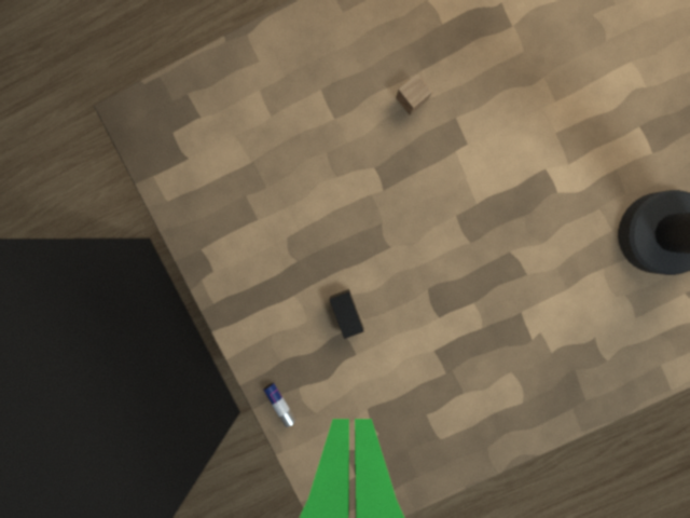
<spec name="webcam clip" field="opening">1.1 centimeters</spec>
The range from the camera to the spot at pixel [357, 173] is 40.7 centimeters.
